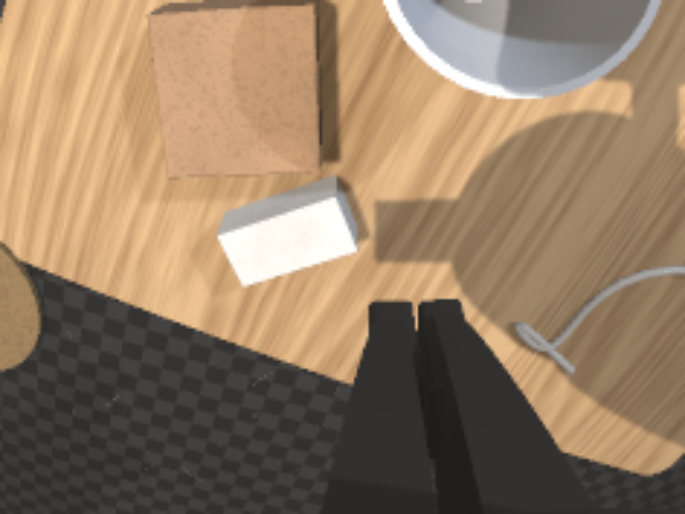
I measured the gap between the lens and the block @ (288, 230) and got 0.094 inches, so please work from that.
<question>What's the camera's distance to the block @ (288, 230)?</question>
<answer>I think there's been a mix-up: it looks like 9.7 inches, not 0.094 inches.</answer>
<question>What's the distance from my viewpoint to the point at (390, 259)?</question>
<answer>About 10.9 inches</answer>
